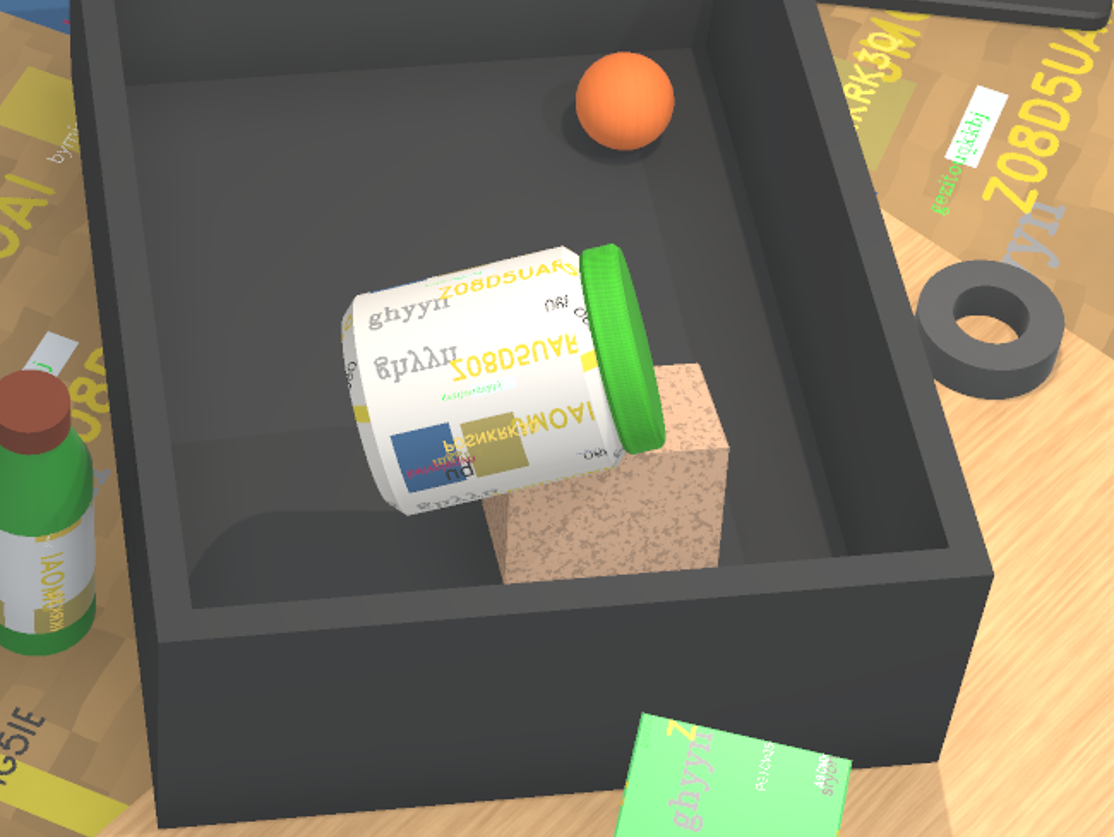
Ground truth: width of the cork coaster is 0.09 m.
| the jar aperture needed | 0.11 m |
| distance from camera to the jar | 1.28 m |
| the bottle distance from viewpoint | 1.31 m |
